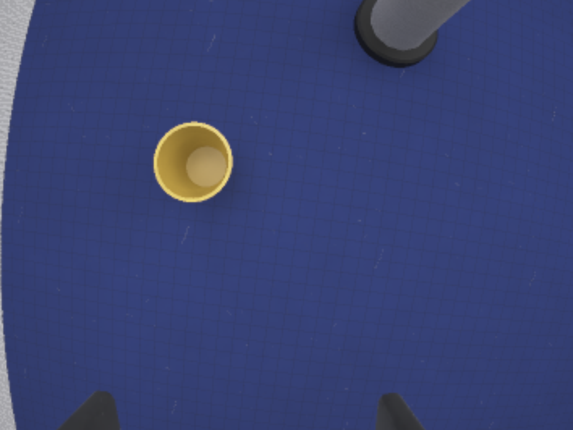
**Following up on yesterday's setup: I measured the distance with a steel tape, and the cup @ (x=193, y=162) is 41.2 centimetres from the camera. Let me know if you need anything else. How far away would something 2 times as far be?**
82.4 centimetres

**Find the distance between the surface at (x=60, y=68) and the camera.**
40.2 centimetres

